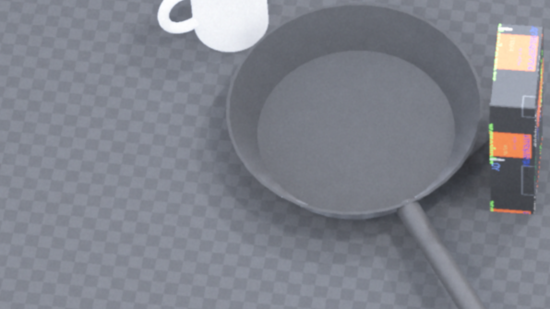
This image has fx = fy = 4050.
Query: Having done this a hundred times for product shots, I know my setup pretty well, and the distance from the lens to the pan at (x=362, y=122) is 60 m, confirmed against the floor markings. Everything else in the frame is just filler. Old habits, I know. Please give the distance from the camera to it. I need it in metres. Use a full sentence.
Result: About 3.81 m, going by the photo. Is 60 m a typo?
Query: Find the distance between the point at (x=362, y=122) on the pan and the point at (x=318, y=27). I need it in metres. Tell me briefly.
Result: Approximately 0.1 m.
